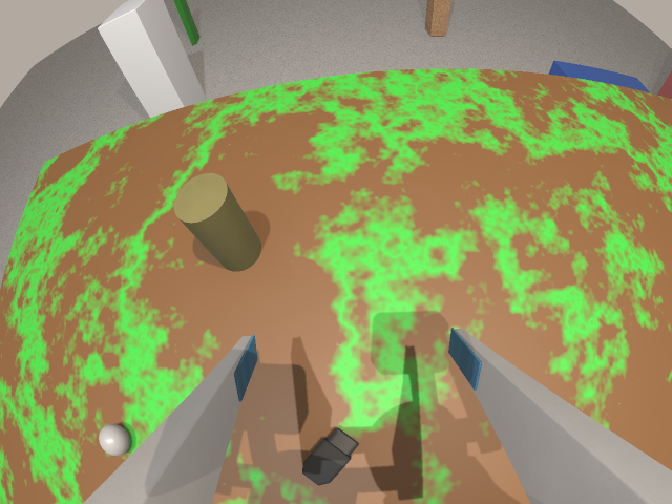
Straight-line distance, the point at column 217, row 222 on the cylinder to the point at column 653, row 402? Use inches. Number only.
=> 14.3
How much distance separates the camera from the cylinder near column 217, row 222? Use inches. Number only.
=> 7.1
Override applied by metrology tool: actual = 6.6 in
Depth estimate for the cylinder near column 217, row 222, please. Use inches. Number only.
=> 6.6
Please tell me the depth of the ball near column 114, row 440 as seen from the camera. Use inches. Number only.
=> 6
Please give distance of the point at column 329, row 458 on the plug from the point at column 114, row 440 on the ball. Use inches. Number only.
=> 5.6
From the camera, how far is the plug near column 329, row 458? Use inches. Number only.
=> 6
